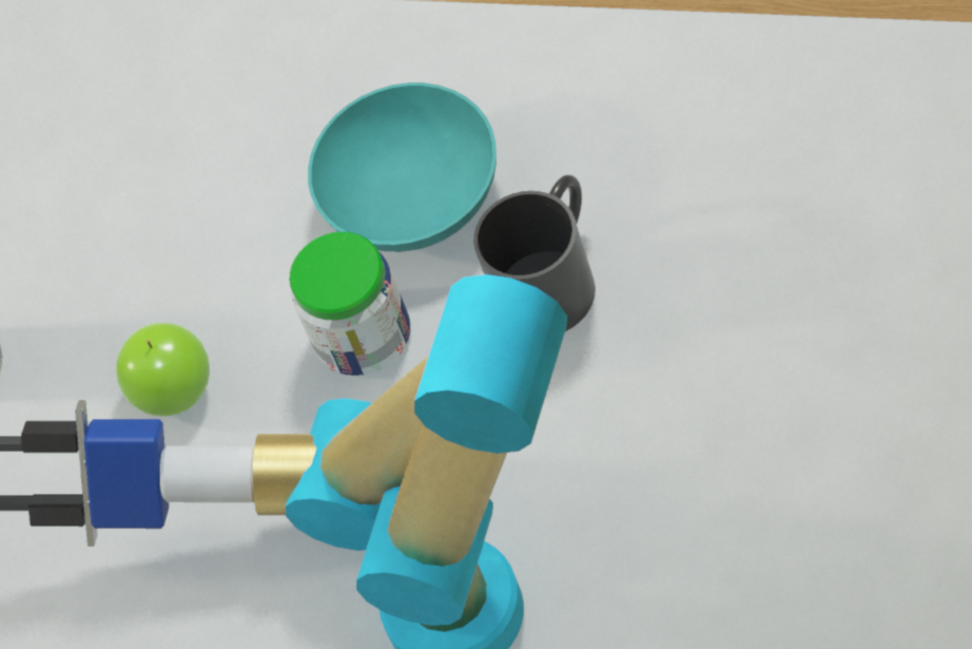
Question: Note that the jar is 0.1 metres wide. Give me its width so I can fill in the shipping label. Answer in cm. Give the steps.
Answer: Actual span = 10.0 cm (as stated)
Answer: 10.0 cm
